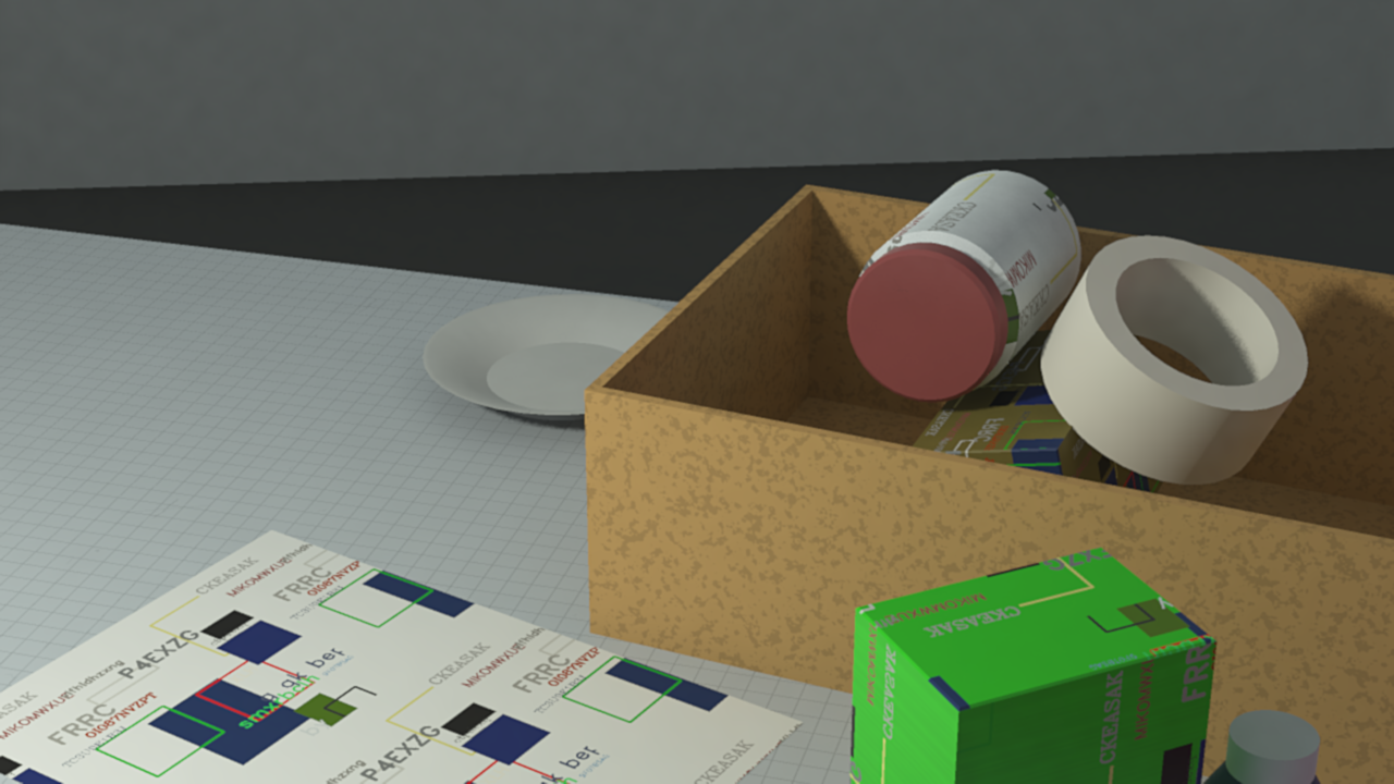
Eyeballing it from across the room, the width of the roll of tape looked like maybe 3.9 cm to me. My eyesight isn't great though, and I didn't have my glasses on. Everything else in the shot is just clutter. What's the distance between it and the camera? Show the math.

Real span ≈ 10.0 cm
Edge pixels: (1070, 299), (1274, 422)
Apparent span = √((1274 − 1070)² + (422 − 299)²) = 238 px
Focal length ≈ 2410 px
Distance = focal length × real span / apparent span = 2410 × 10.0 / 238 = 101.3 cm
